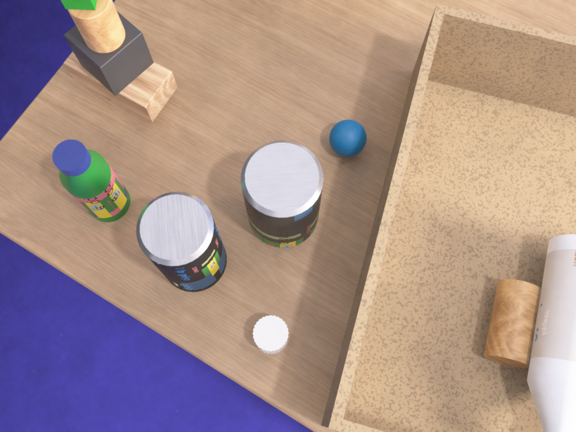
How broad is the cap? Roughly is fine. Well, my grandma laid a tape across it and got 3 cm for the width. 3 cm
